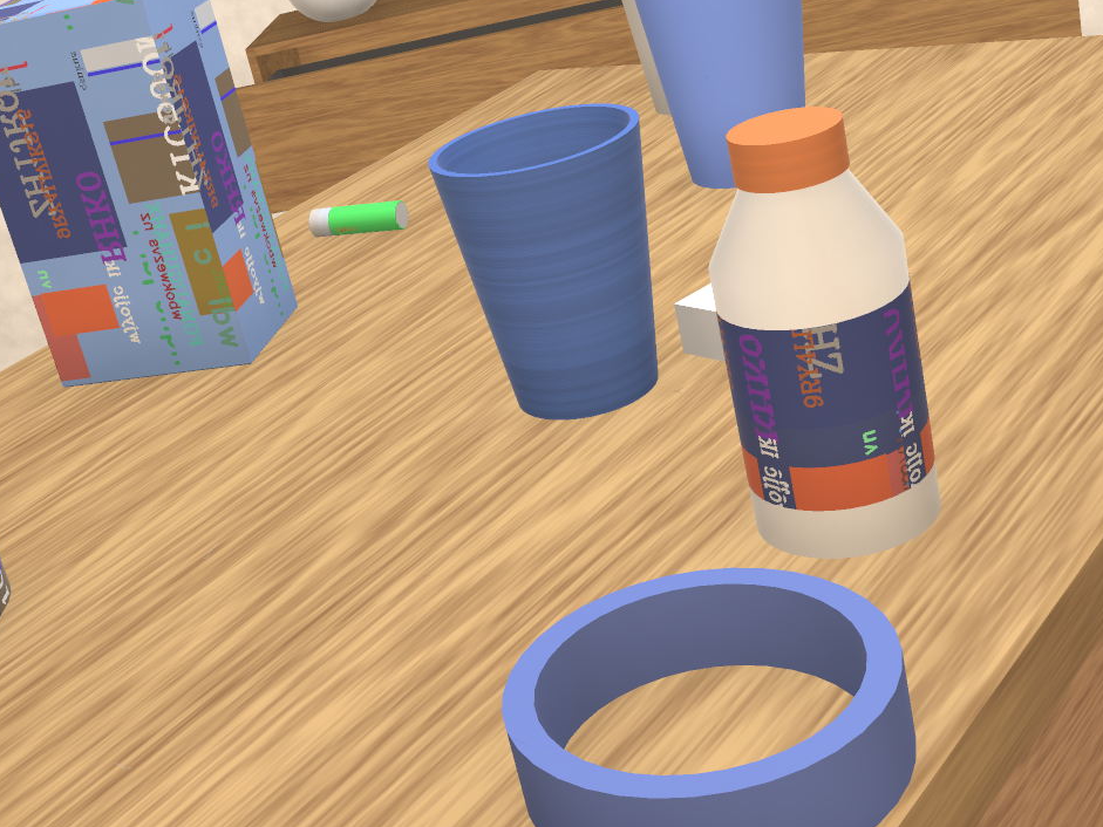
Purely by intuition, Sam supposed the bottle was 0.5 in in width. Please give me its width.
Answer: approximately 2 in
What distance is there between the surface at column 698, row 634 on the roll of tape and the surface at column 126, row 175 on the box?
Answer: approximately 14.1 in
